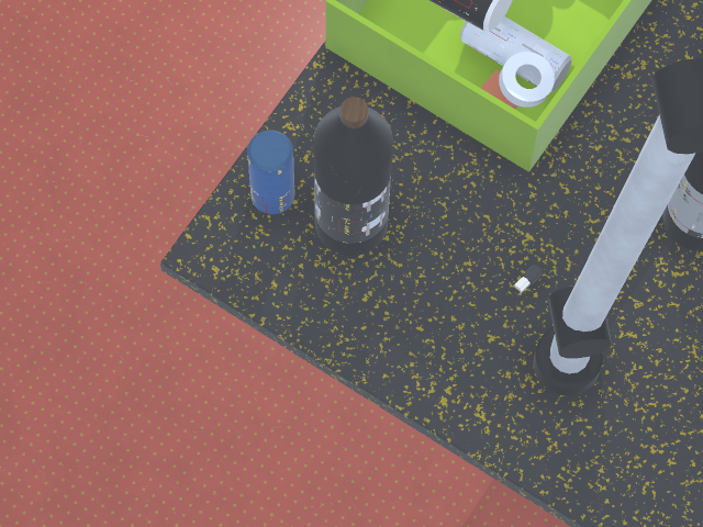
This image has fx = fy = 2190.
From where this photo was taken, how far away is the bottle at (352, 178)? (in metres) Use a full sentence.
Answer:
Measured from the camera, the bottle at (352, 178) is 2.42 m away.
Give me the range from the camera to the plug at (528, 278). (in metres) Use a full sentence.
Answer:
The depth of the plug at (528, 278) is 2.6 m.
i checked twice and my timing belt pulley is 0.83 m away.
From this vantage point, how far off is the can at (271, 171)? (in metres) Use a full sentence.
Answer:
The distance between the lens and the can at (271, 171) is 2.53 m.
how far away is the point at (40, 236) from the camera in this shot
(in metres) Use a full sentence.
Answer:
The point at (40, 236) sits 3.45 m from the camera.
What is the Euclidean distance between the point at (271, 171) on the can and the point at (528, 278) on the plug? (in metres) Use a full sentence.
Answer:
Going straight from the point at (271, 171) on the can to the point at (528, 278) on the plug covers 0.34 m.
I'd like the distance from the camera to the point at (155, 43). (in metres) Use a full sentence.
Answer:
The scene depth at the point at (155, 43) is 3.58 m.
